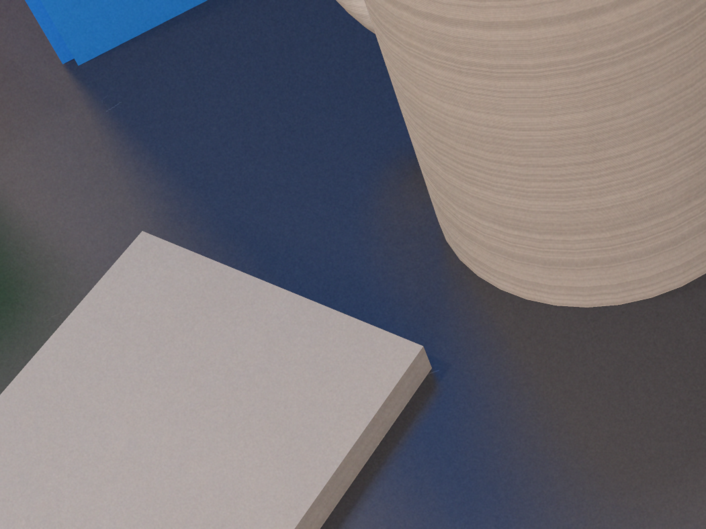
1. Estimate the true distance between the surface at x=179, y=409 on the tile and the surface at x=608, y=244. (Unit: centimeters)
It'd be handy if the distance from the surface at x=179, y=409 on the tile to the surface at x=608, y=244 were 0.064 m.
8.6 cm
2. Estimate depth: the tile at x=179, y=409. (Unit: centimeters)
24.3 cm
